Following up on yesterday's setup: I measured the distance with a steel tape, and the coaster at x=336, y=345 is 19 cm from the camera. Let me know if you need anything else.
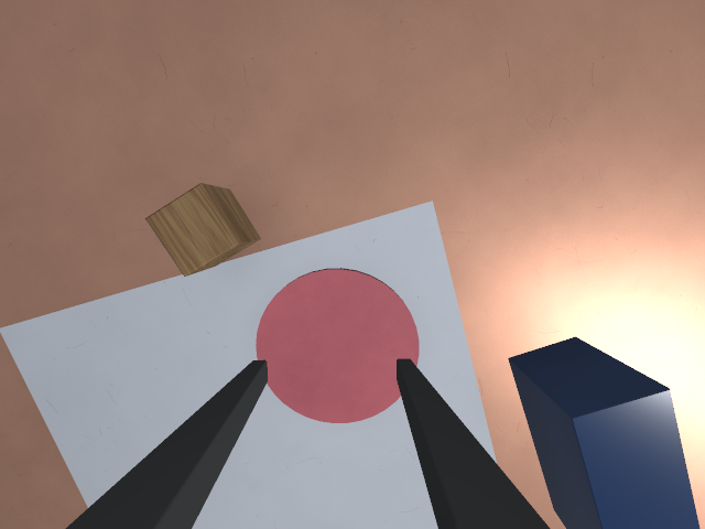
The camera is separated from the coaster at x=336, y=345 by 19 cm.
